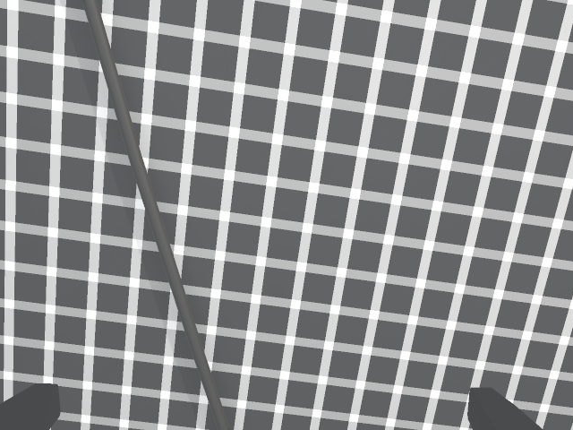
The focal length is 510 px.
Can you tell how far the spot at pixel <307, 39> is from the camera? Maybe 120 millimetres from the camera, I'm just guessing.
around 140 millimetres

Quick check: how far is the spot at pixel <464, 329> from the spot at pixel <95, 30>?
around 139 millimetres

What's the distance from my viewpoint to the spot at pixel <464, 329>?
around 159 millimetres

